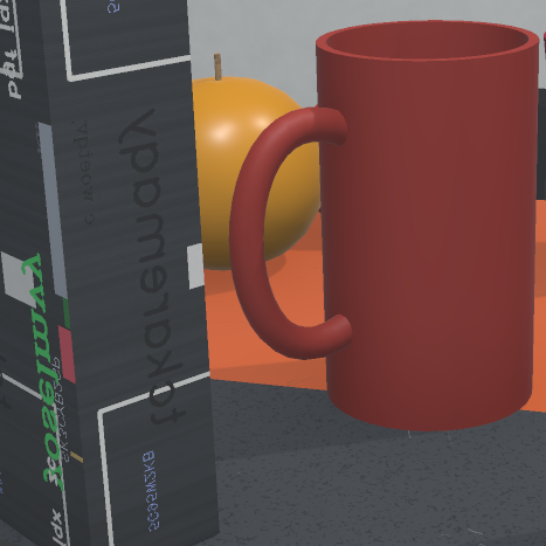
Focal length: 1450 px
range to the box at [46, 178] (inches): 12.9
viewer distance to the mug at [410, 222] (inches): 16.2
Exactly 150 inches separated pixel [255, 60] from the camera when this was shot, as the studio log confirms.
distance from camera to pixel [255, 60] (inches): 150
